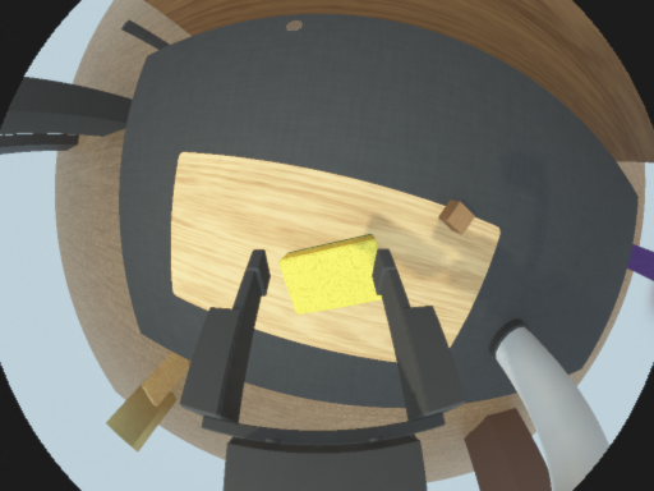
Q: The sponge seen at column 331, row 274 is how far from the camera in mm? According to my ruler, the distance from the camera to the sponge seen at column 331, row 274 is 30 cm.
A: 300
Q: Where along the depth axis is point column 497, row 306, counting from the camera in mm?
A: 331
